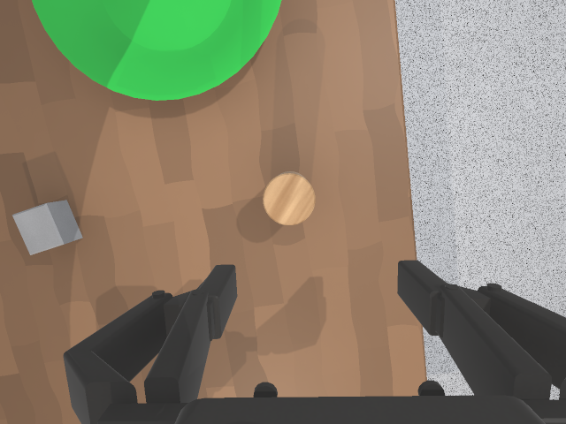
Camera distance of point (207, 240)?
Roughly 243 mm
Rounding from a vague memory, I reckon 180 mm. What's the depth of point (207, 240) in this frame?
Roughly 243 mm
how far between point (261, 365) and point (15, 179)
Roughly 242 mm
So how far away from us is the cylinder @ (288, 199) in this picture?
Roughly 180 mm
